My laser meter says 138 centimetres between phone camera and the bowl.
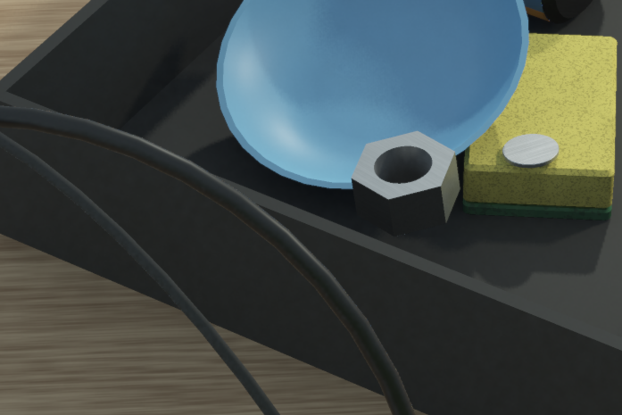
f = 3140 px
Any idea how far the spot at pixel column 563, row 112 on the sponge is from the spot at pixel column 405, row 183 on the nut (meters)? 0.11
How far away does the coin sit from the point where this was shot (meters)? 1.33
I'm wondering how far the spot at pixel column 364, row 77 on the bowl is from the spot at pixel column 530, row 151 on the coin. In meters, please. 0.09
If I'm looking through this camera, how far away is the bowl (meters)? 1.38
